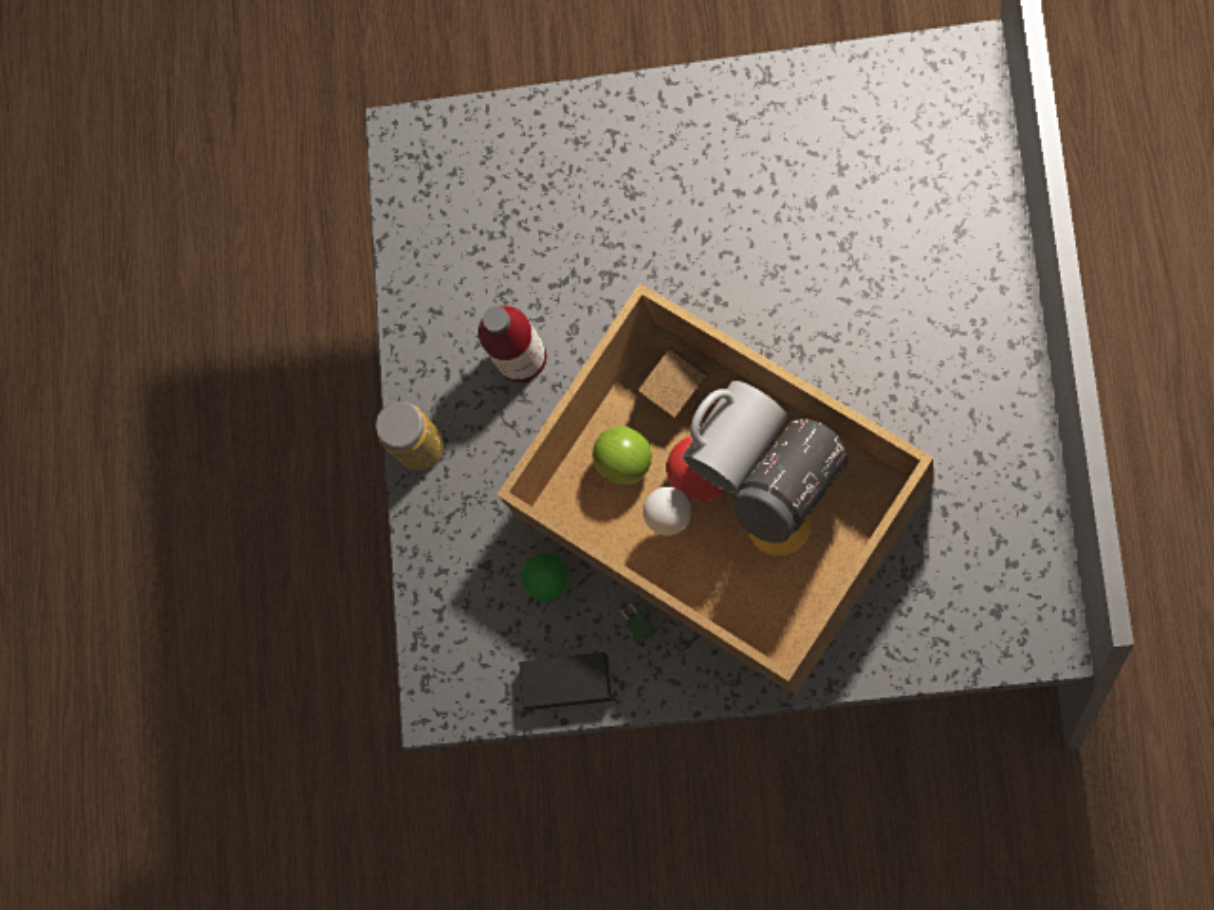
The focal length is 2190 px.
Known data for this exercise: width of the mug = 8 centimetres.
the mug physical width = 8 centimetres
